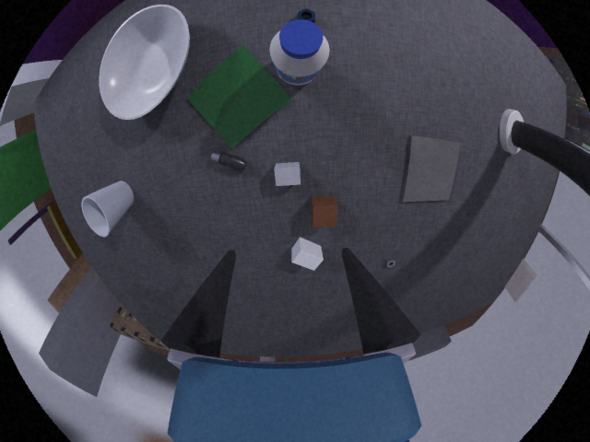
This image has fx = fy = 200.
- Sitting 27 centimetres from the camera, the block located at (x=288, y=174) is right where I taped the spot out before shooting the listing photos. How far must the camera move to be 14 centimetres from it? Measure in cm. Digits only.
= 13
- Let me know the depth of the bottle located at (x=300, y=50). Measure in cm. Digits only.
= 11.6
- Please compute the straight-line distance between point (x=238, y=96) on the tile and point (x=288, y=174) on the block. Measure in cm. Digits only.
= 13.7
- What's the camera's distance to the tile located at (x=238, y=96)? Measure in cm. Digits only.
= 22.8
